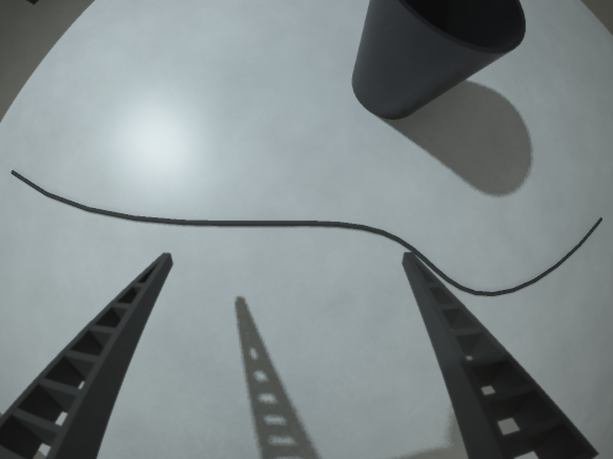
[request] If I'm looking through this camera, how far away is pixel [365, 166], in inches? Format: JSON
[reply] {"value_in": 8.7}
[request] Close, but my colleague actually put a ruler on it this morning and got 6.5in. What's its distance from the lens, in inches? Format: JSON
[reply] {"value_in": 6.5}
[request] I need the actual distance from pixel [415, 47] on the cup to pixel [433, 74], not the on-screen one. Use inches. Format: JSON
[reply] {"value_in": 0.6}
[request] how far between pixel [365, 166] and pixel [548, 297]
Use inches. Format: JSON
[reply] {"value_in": 5.9}
